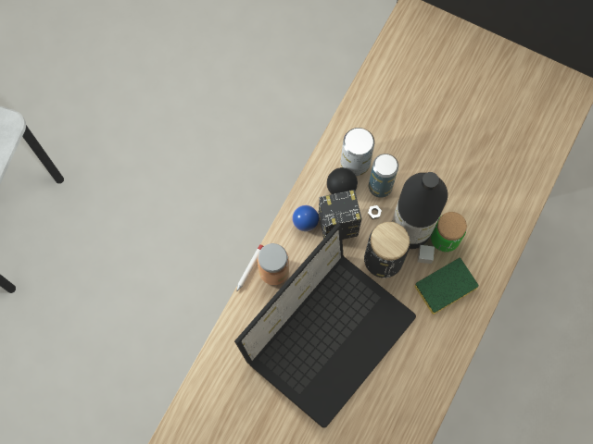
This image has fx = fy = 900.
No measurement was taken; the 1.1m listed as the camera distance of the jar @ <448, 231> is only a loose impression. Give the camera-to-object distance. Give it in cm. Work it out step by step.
Actual size ≈ 6.0 cm
Edges: (435, 225), (462, 238)
Size in pixels = √((462 - 435)² + (238 - 225)²) = 30 px
Distance = focal length × actual size / size in pixels = 900 × 6.0 / 30 = 180.0 cm
